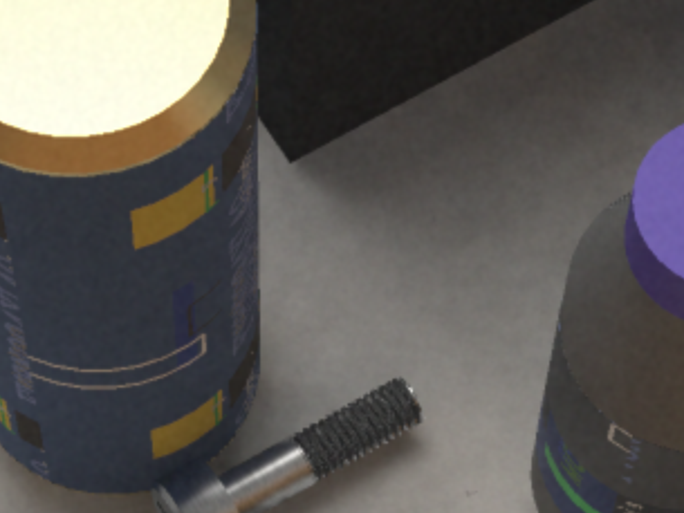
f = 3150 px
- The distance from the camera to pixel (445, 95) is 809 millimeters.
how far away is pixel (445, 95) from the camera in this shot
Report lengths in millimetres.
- 809 millimeters
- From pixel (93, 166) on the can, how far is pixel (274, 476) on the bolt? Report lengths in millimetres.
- 159 millimeters
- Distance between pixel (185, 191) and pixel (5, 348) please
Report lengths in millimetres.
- 85 millimeters
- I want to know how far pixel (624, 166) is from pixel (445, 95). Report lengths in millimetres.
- 50 millimeters
